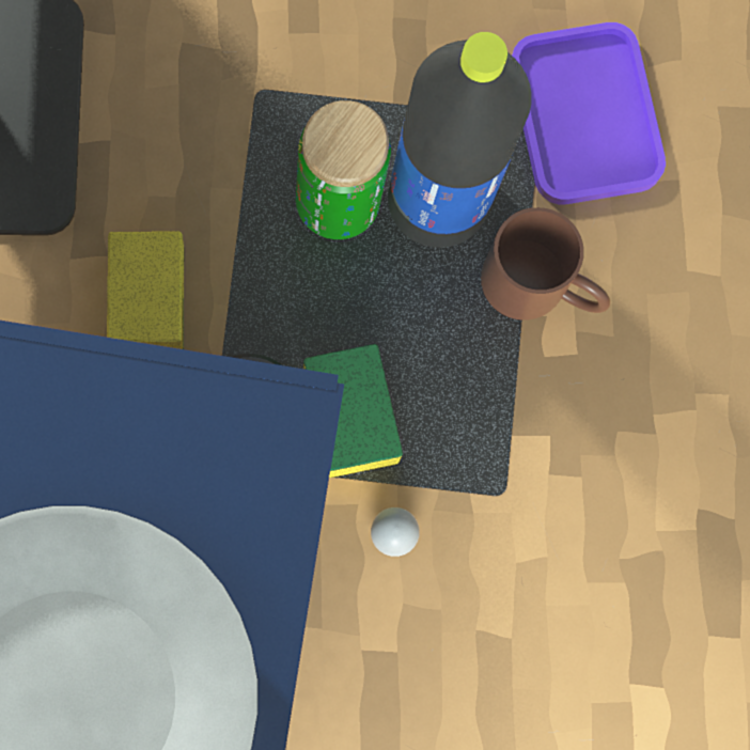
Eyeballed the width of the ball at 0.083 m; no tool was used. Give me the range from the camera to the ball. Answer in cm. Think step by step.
Actual span ~ 3.9 cm
Edges: (378, 514), (412, 548)
Span in the image = sqrt((412 - 378)**2 + (548 - 514)**2) = 48 px
Focal length ~ 1690 px
Distance = focal length * actual span / span in the image = 1690 * 3.9 / 48 = 137.3 cm
